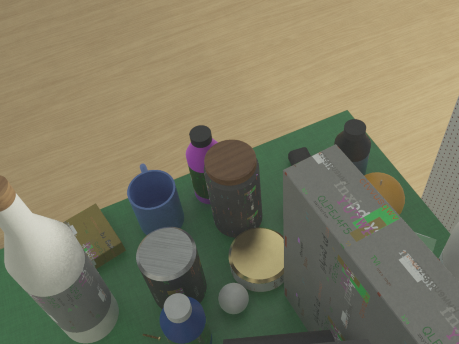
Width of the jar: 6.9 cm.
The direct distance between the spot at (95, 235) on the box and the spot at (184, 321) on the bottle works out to 23.2 cm.
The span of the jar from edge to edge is 6.9 cm.
